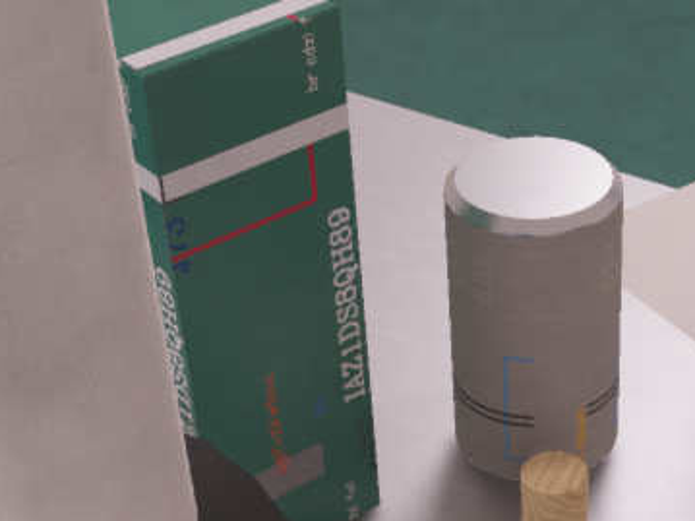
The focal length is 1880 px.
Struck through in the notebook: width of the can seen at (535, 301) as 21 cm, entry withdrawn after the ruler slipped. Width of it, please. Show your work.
Depth: about 70.6 cm
Opposite edges: (450, 309), (620, 309)
Apparent size = 620 - 450 = 170 px
Actual size = depth * apparent size / focal length = 70.6 * 170 / 1880 = 6.4 cm
